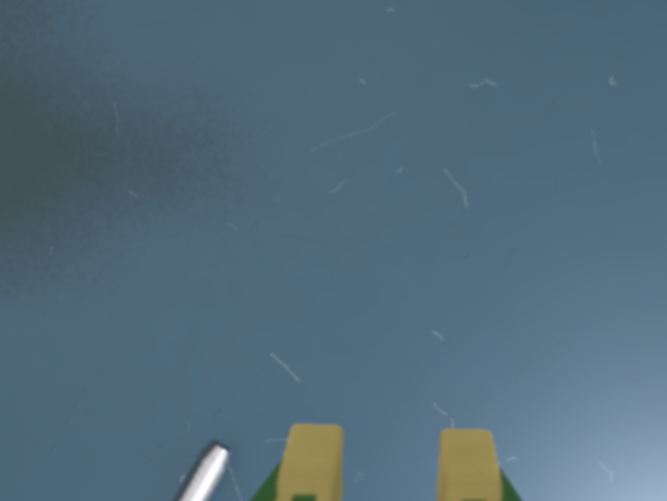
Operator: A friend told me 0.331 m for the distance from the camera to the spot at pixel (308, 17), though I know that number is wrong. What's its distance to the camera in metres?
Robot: 0.389
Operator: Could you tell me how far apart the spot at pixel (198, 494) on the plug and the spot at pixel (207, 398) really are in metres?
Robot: 0.036
